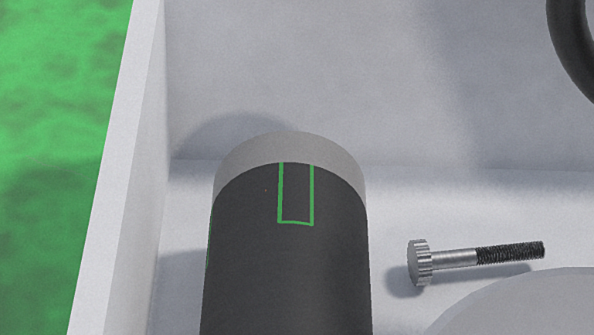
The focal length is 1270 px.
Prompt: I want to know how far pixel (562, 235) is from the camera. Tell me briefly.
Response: Seen from the camera, pixel (562, 235) lies at a depth of 42 cm.

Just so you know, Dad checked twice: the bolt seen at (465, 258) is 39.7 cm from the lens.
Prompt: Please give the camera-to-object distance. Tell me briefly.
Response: Measured from the camera, the bolt seen at (465, 258) is 39.7 cm away.

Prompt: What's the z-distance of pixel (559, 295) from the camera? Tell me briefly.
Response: The z-distance from the camera to pixel (559, 295) is 34.6 cm.

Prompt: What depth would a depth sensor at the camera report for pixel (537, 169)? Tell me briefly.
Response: Seen from the camera, pixel (537, 169) lies at a depth of 44.6 cm.

